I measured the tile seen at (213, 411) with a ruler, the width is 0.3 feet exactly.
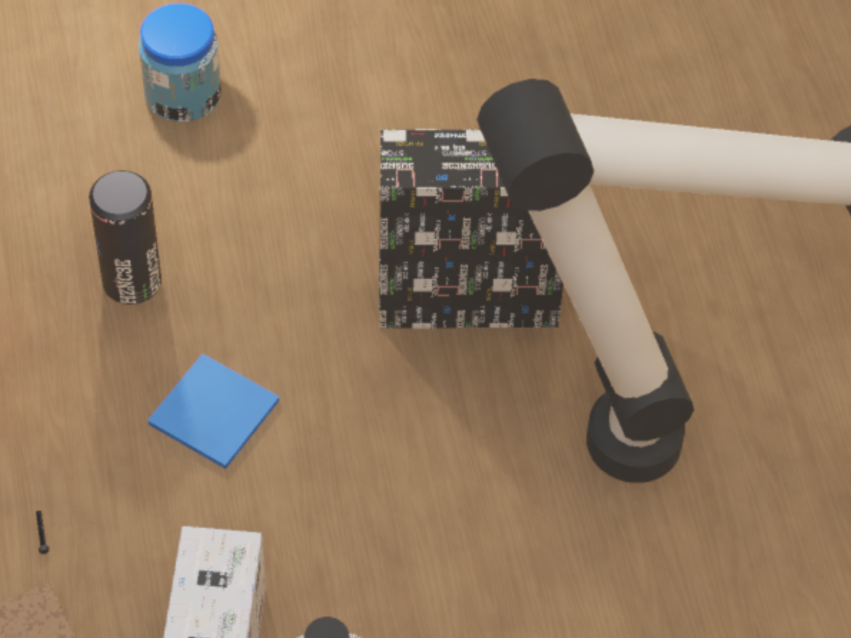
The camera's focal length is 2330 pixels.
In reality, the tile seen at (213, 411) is 0.3 feet wide.
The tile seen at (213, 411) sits 7.4 feet from the camera.
